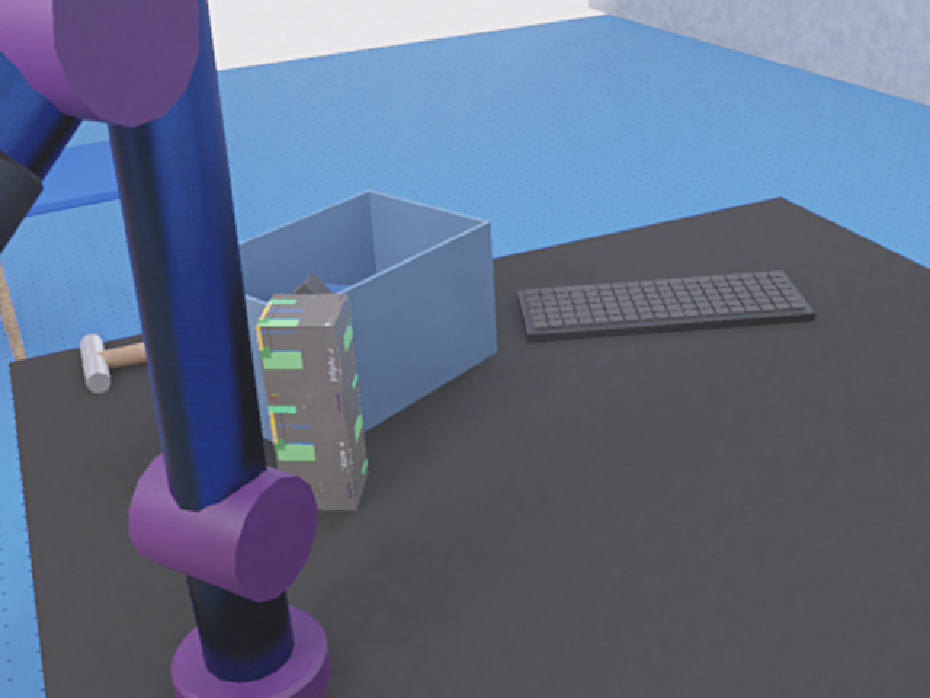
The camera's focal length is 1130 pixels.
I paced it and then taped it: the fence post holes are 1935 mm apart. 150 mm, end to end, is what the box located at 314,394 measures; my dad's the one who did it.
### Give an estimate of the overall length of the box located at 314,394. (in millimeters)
150 mm

